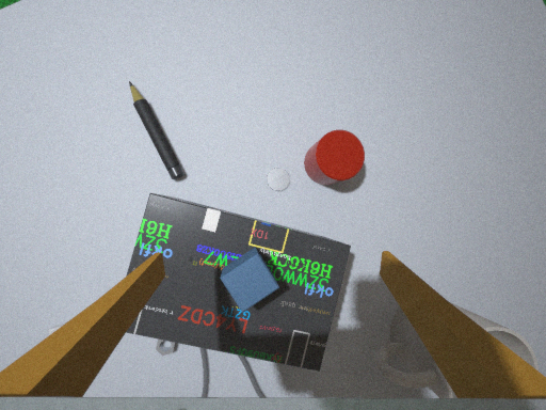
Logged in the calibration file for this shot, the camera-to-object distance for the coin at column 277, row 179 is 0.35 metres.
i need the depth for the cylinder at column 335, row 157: 0.301 metres.
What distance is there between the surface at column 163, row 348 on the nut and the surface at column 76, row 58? 0.372 metres.
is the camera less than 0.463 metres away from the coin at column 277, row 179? Yes.
